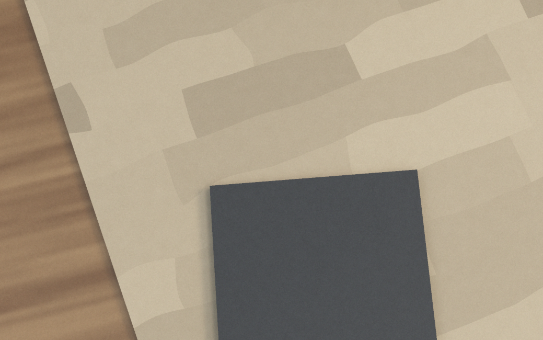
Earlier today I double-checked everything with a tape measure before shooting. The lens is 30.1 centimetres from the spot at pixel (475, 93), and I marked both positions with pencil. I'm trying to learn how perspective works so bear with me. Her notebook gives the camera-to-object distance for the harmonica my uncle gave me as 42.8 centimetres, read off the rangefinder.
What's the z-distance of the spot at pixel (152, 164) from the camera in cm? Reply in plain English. The range from the camera to the spot at pixel (152, 164) is 29.8 centimetres.
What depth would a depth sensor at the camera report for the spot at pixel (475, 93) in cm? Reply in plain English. The spot at pixel (475, 93) is at a depth of 30.1 centimetres.
